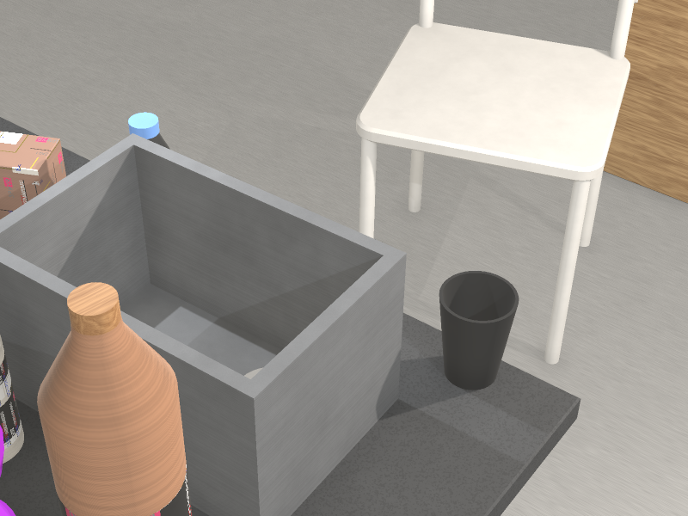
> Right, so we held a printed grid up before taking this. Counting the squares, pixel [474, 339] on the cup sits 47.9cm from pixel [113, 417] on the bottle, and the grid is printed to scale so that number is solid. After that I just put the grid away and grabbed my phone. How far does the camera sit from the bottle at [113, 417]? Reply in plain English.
In camera coordinates, the bottle at [113, 417] has a depth of 84.7cm.
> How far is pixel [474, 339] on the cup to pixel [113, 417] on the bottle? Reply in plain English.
Between pixel [474, 339] on the cup and pixel [113, 417] on the bottle, the distance is 47.9cm.
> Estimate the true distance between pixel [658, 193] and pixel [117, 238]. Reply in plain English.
Between pixel [658, 193] and pixel [117, 238], the distance is 220.2cm.
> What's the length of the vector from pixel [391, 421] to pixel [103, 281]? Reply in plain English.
A string stretched from pixel [391, 421] to pixel [103, 281] would measure 36.2cm.
